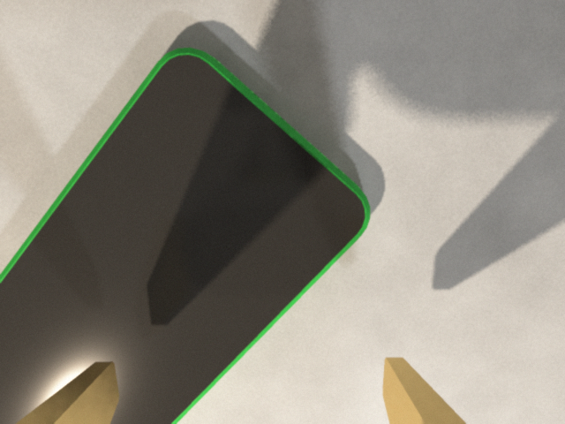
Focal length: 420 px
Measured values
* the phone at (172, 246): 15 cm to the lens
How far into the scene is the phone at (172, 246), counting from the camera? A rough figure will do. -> 15 cm
